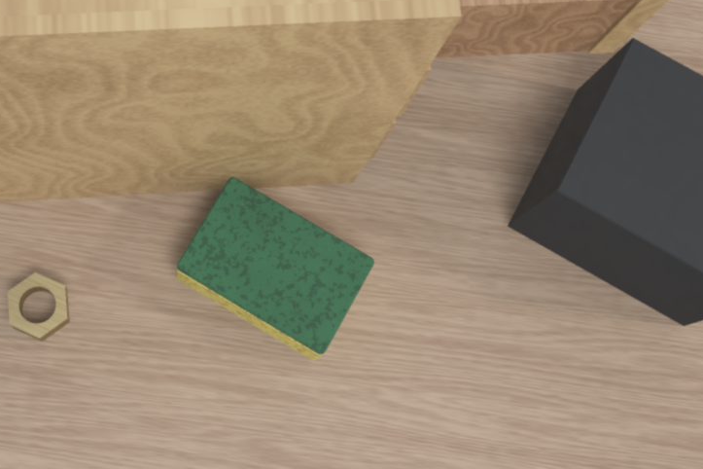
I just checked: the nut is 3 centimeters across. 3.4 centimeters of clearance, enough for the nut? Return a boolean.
true
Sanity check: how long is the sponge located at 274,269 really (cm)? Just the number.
7.9
